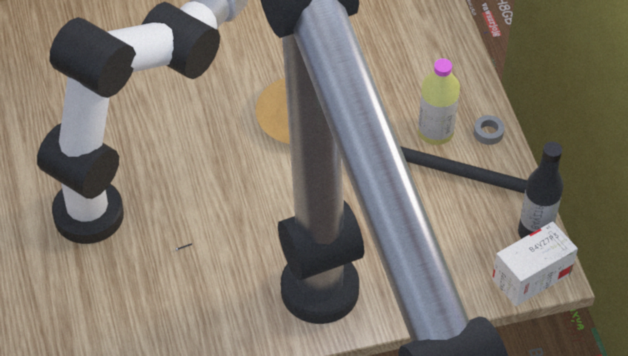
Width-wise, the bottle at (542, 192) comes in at 0.06m.
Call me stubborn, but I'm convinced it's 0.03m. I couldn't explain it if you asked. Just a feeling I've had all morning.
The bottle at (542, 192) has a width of 0.06m.
